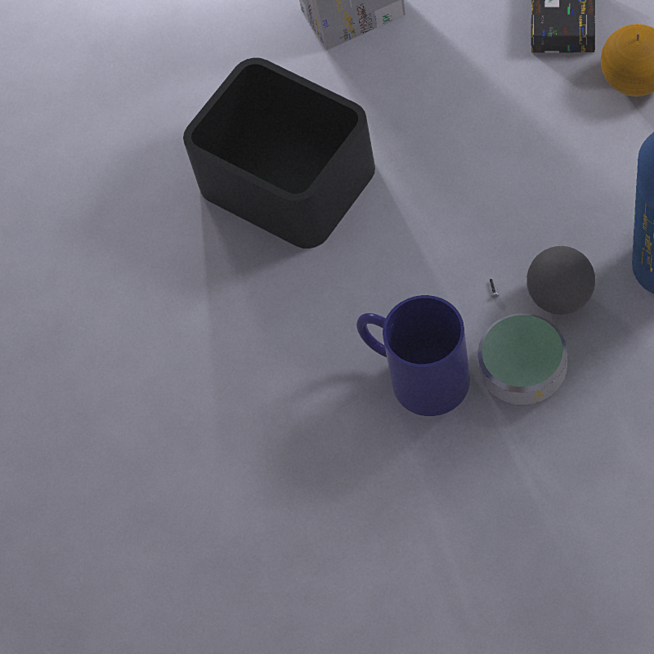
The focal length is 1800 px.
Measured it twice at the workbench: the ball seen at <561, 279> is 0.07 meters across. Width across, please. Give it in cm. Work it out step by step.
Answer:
Actual size = 7.0 cm (as stated)
Answer: 7.0 cm
